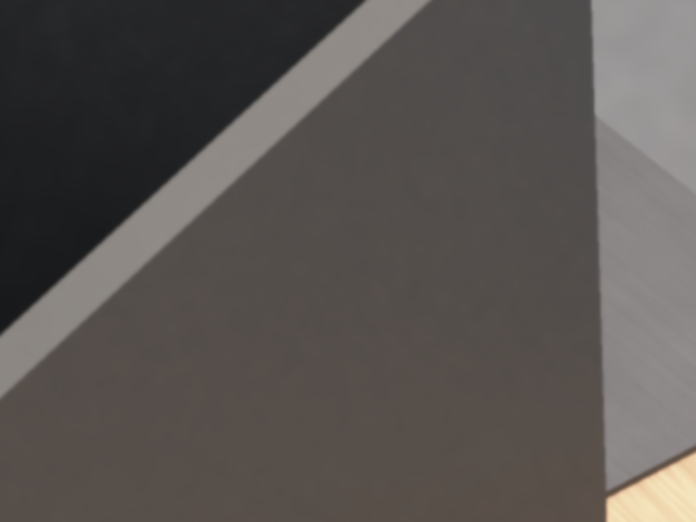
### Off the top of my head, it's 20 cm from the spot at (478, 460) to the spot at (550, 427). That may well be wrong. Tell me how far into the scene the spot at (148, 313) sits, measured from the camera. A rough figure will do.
Estimated at 119 cm.

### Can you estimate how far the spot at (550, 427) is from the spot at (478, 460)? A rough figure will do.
Roughly 3 cm in a straight line.

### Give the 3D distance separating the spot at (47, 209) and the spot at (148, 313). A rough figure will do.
I get 25 cm.

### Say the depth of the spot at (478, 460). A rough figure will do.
133 cm or so.

